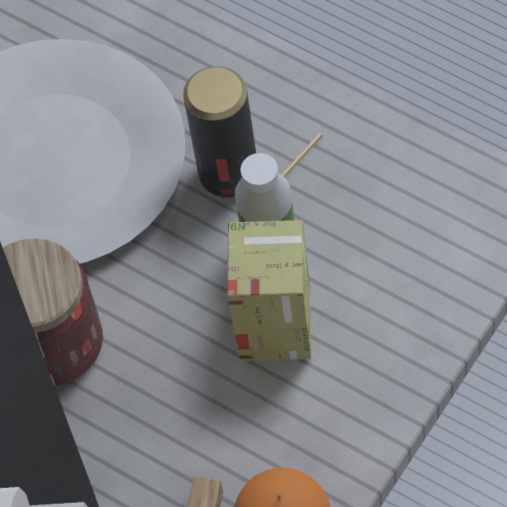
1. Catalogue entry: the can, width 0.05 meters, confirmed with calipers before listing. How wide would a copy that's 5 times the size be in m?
0.25 meters
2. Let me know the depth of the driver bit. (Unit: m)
About 1.84 meters
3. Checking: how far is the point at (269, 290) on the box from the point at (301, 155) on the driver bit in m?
About 0.22 meters
